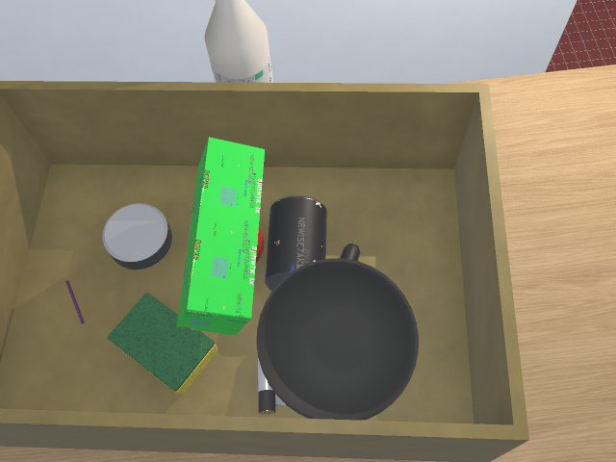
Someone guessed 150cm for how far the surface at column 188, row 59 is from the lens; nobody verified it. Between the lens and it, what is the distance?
129.5cm.
